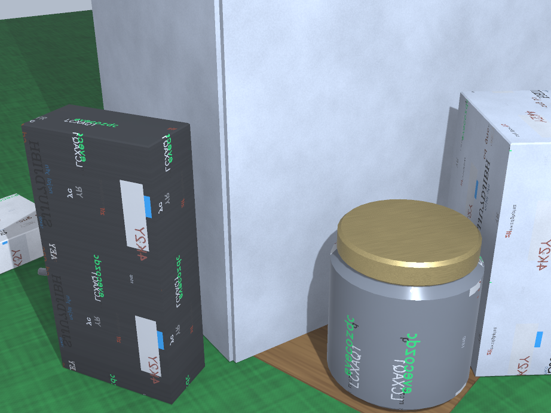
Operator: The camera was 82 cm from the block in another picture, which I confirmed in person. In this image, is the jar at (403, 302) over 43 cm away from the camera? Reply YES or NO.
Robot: NO
